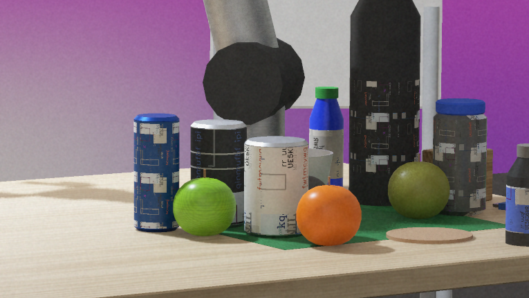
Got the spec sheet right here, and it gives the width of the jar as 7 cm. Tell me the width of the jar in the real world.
7 cm
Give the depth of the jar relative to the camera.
371 cm
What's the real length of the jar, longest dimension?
15 cm
